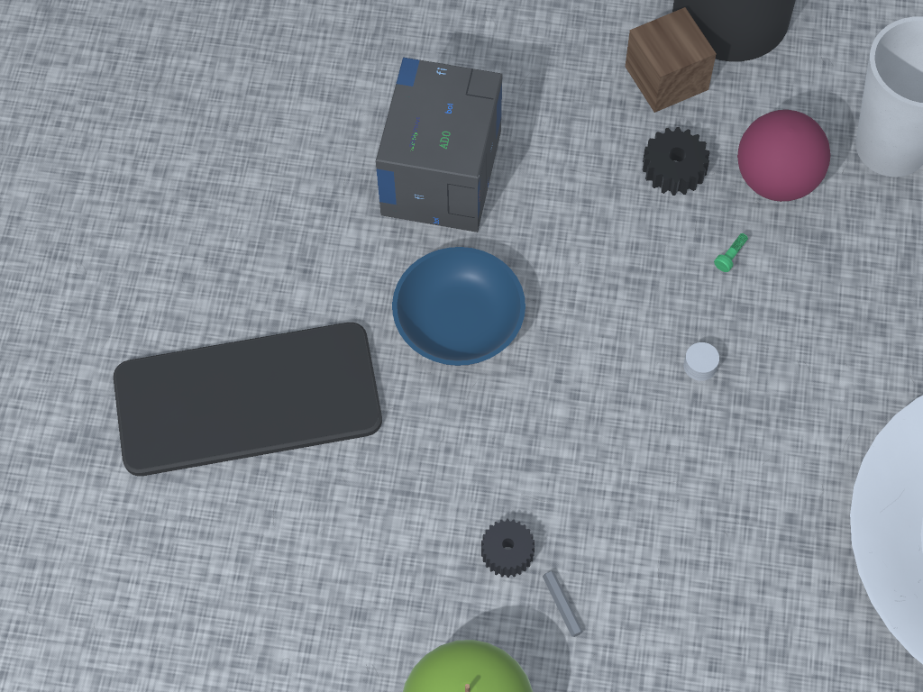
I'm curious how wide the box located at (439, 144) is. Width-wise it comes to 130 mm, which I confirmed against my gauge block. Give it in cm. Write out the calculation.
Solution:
Actual span = 13.0 cm (given)
Answer: 13.0 cm
